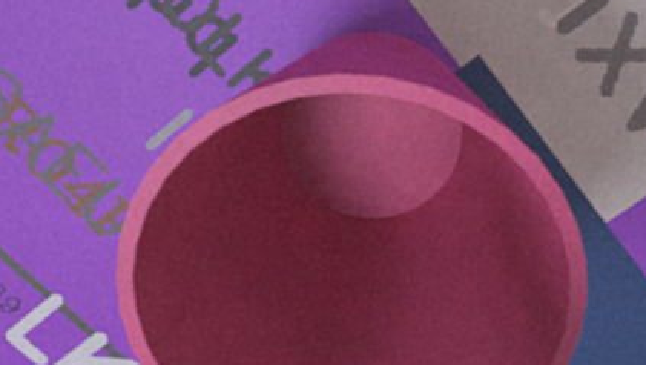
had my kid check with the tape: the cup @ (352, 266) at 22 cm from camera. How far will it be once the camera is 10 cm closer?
12 cm.
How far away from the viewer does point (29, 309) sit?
27.2 cm.
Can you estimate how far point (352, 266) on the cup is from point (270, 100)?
10 cm.
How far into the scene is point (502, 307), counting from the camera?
17.1 cm.
